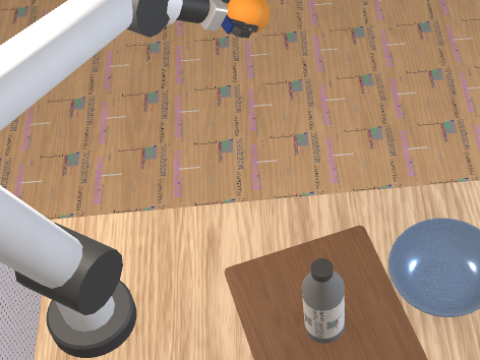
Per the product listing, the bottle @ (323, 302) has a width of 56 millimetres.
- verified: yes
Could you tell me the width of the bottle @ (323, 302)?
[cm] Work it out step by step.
Physical span = 5.6 cm (your figure)
No estimate is needed, so the answer is 5.6 cm.
